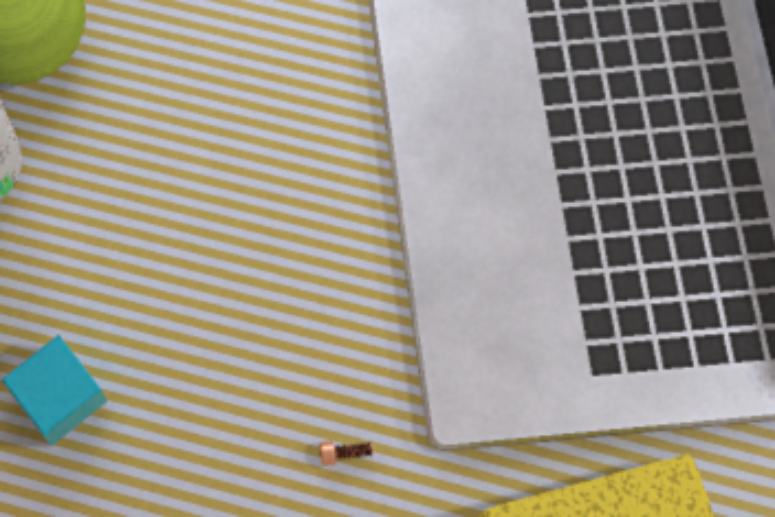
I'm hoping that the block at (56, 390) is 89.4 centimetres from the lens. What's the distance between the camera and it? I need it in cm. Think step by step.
Real size ≈ 3.5 cm
Endpoints: (27, 411), (83, 368)
Size in pixels = √((83 − 27)² + (411 − 368)²) = 71 px
Focal length ≈ 1570 px
Depth = focal length × real size / size in pixels = 1570 × 3.5 / 71 = 77.4 cm
